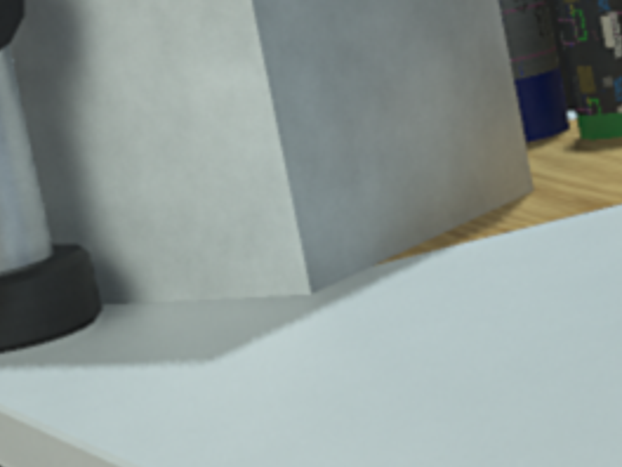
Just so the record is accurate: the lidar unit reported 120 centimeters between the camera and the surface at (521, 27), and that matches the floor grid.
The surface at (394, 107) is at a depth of 94.4 centimeters.
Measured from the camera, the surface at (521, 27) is 120 centimeters away.
